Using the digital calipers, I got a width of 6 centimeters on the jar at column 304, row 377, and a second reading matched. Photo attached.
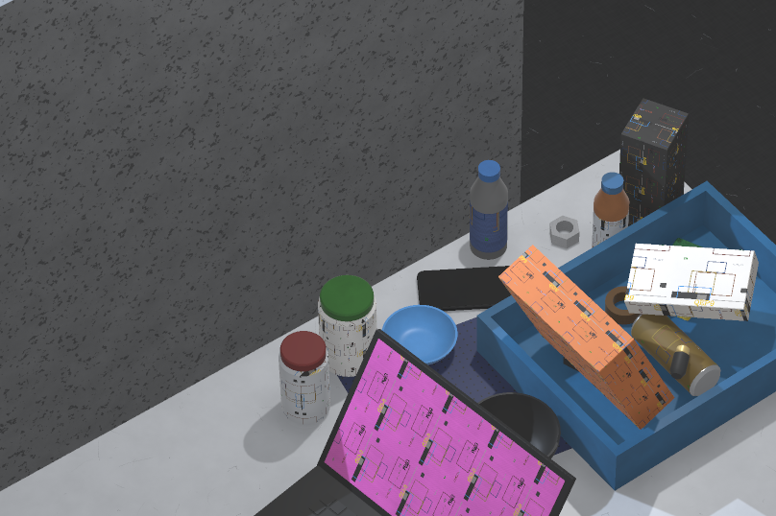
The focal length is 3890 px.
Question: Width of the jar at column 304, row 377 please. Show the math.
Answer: True span = 6.0 cm (from the question)
So the width is 6.0 cm.
